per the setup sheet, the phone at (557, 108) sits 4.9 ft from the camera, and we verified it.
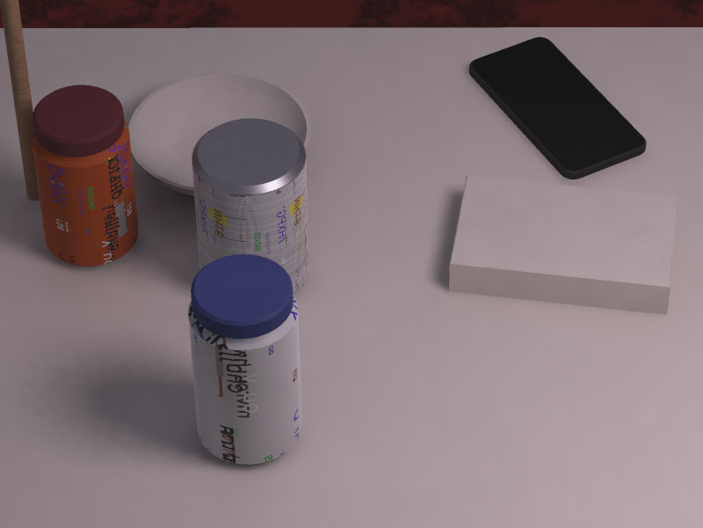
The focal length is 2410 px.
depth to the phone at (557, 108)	4.9 ft
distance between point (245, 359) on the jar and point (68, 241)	0.7 ft
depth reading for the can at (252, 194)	4.3 ft
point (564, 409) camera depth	4.3 ft
